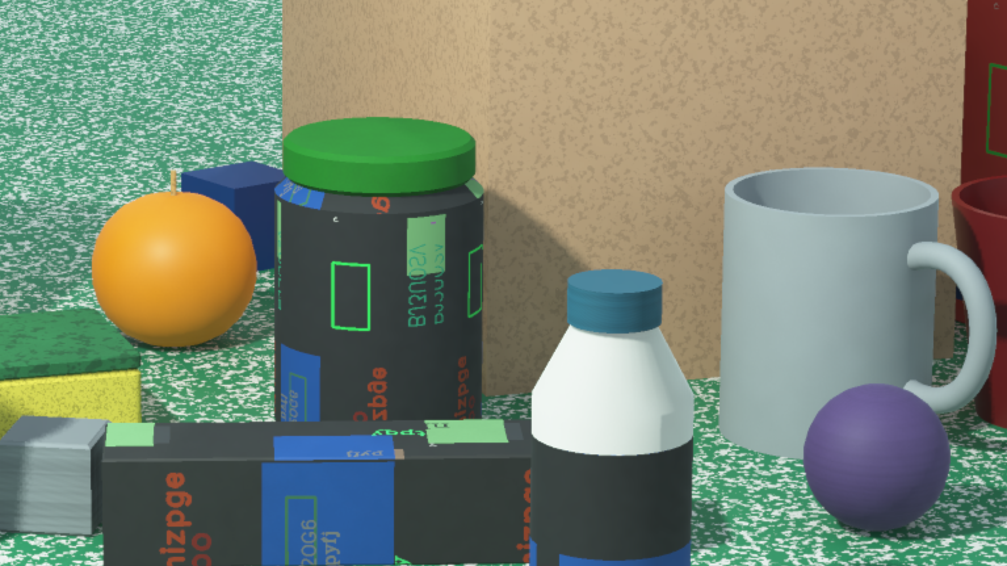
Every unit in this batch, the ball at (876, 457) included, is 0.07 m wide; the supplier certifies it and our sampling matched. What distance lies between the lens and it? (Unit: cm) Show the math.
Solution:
Real size = 7.0 cm, as given
Opposite edges: (804, 457), (949, 457)
Size in the image = 949 - 804 = 145 px
Focal length ≈ 4030 px
Depth = focal length · real size / size in the image = 4030 · 7.0 / 145 = 194.6 cm
